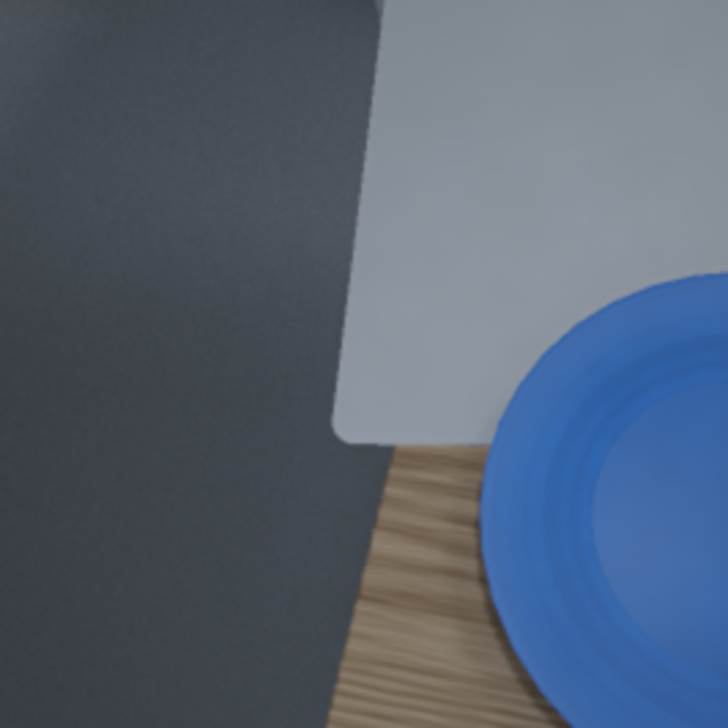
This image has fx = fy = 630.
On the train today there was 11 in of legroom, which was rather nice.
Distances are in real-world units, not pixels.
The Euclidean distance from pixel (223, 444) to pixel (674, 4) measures 19.6 in.
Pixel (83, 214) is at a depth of 17.3 in.
